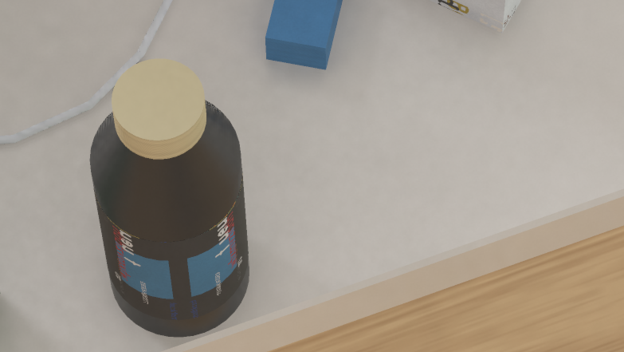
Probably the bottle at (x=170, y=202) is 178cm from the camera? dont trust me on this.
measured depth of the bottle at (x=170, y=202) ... 94cm
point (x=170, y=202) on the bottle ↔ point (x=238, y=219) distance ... 4cm
